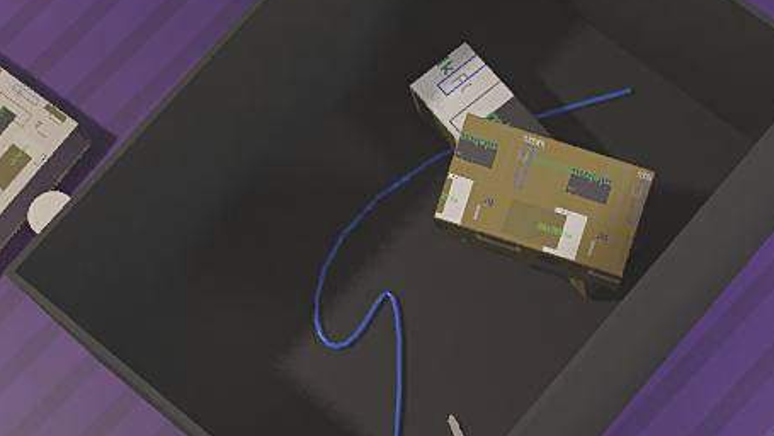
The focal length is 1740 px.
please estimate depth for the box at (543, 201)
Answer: 1.04 m
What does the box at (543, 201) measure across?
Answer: 0.076 m
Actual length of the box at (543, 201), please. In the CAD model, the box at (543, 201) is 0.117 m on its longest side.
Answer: 0.117 m
